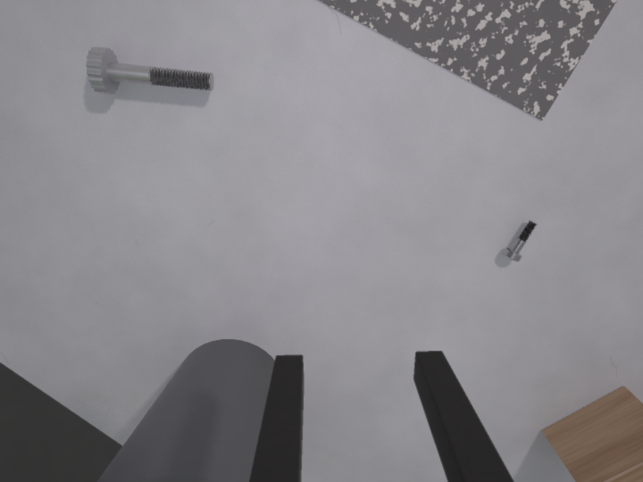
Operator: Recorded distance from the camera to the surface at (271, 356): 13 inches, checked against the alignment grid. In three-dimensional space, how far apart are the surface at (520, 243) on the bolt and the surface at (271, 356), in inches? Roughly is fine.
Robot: 8 inches
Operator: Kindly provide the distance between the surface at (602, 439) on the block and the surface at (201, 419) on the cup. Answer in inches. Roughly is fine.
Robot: 12 inches
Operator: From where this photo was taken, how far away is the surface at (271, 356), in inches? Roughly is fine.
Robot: 13 inches
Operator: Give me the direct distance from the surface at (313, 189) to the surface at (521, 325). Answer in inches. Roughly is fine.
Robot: 8 inches
